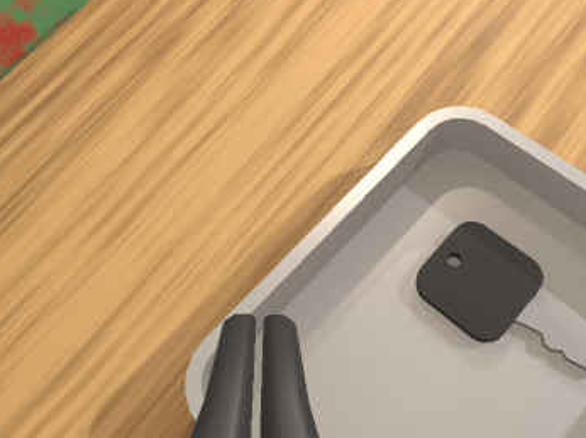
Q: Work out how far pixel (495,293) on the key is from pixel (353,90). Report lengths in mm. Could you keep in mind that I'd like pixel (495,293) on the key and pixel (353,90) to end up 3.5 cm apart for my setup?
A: 81 mm
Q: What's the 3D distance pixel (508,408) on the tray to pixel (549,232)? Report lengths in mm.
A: 50 mm
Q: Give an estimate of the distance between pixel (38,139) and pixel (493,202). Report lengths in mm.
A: 150 mm
